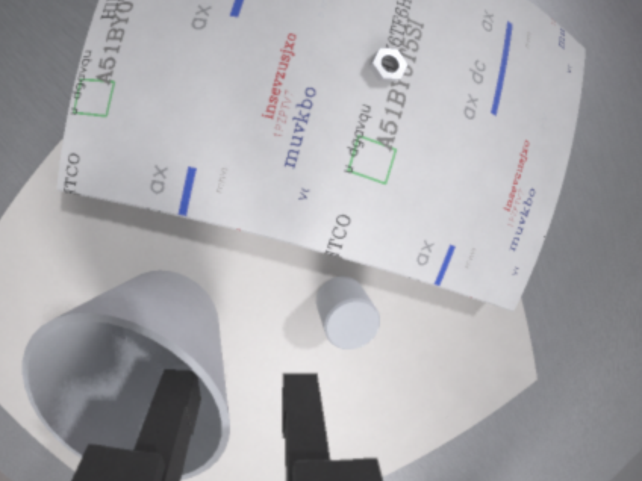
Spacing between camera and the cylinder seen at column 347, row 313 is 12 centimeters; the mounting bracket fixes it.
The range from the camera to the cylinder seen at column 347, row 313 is 12 centimeters.
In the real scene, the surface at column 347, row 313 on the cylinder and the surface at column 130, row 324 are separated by 7 centimeters, point to point.
